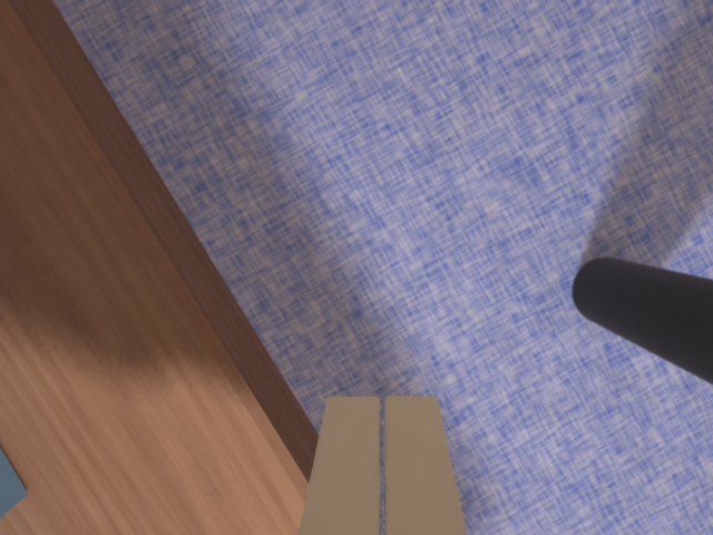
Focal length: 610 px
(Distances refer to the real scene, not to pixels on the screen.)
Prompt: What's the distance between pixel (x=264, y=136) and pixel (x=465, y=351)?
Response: approx. 38 centimetres

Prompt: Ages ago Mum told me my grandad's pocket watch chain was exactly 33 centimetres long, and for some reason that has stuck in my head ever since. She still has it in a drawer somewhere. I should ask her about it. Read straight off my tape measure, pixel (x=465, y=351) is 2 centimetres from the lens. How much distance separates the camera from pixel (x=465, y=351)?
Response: 2 centimetres can't be right. It looks like about 80.4 centimetres.

